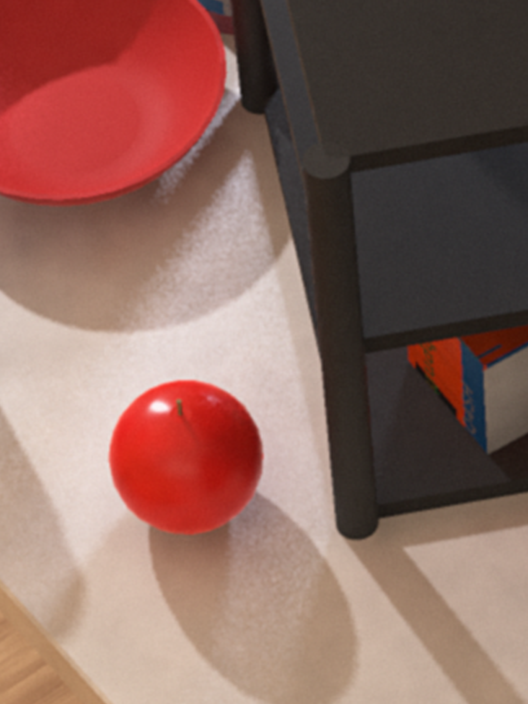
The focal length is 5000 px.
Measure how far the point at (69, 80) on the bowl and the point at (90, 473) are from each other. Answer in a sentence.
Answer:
The 3D distance between the point at (69, 80) on the bowl and the point at (90, 473) comes to 0.8 feet.
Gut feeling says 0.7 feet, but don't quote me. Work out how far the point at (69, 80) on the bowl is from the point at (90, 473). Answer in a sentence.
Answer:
A straight line from the point at (69, 80) on the bowl to the point at (90, 473) would be 0.8 feet long.
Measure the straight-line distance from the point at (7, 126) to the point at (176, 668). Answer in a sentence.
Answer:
The point at (7, 126) and the point at (176, 668) are 1.2 feet apart.
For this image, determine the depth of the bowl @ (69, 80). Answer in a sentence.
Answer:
The depth of the bowl @ (69, 80) is 8.5 feet.
